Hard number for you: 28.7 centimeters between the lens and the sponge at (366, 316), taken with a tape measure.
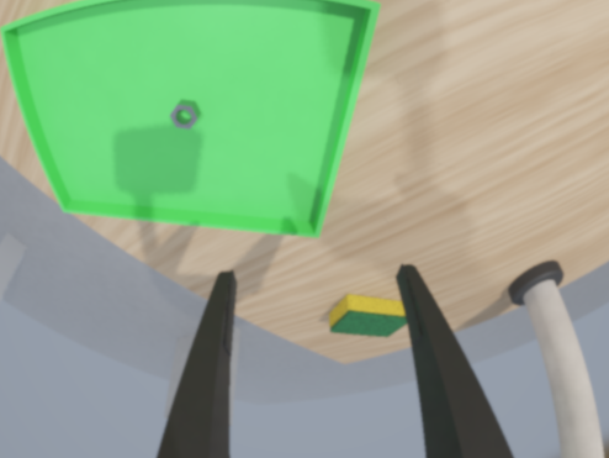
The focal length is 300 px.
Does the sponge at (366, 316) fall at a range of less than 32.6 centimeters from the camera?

yes

